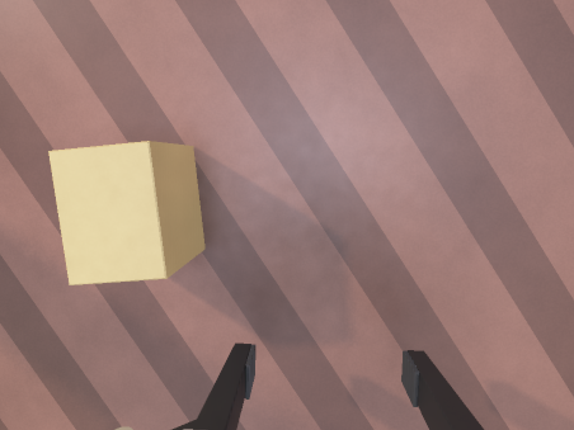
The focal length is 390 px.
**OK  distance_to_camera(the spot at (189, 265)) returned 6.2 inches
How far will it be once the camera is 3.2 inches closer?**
3 inches

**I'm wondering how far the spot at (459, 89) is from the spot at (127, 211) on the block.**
4.8 inches

